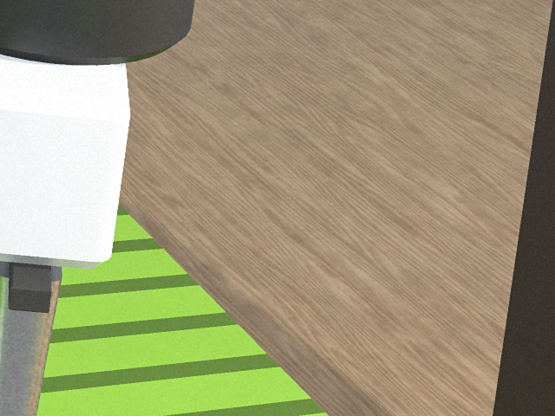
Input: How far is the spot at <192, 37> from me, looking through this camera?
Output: Close to 423.1 centimetres.
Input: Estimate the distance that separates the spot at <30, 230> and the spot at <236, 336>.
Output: Close to 71.6 centimetres.
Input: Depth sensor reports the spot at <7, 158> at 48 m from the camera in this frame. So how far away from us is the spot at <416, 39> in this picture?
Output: I'd say 436.2 centimetres.
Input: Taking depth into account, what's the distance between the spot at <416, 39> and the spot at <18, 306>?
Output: About 390.7 centimetres.
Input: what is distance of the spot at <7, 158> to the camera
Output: I think there's been a mix-up: it looks like 47.8 centimetres, not 48 m.
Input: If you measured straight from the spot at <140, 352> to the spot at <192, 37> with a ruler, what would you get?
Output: 309 centimetres
